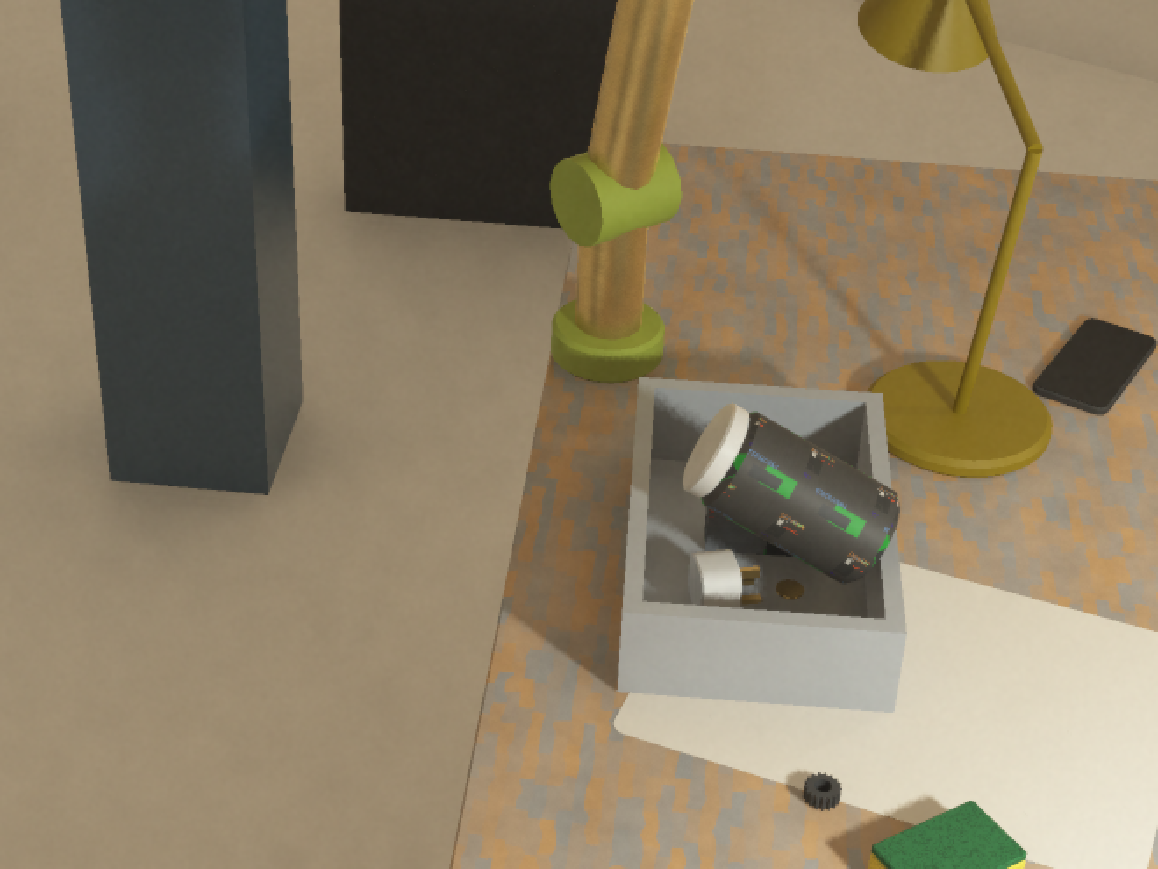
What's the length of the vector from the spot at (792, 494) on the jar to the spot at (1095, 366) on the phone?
Approximately 0.5 m.

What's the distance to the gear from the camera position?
Roughly 1.45 m from the viewpoint.

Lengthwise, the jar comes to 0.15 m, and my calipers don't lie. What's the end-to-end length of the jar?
You said it's 0.15 m.

